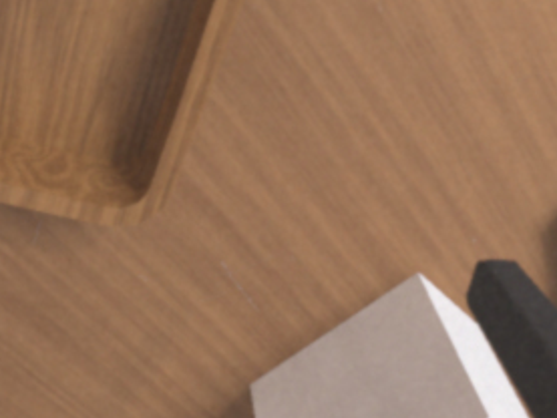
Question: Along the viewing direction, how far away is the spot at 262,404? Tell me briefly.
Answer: Around 10.6 inches.

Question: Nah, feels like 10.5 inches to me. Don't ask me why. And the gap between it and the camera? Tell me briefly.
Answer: Its depth is about 10.6 inches.

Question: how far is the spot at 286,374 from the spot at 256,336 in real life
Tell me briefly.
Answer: That's roughly 0.7 inches.

